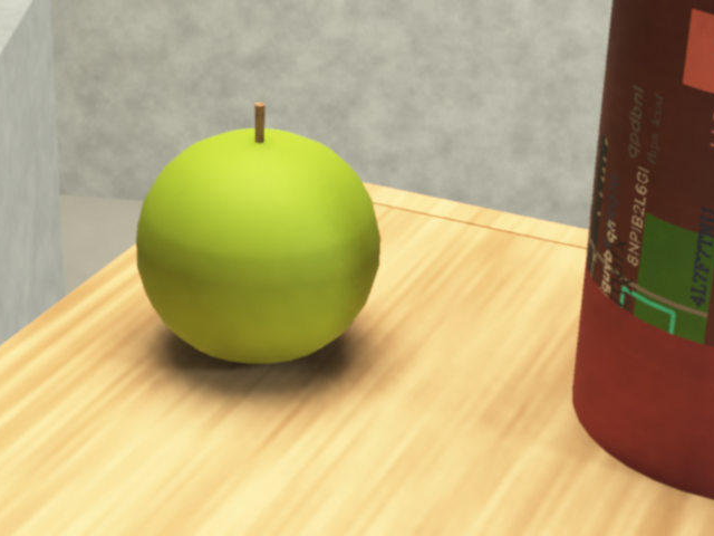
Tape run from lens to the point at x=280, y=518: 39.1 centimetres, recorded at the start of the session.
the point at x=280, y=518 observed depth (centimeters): 39.1
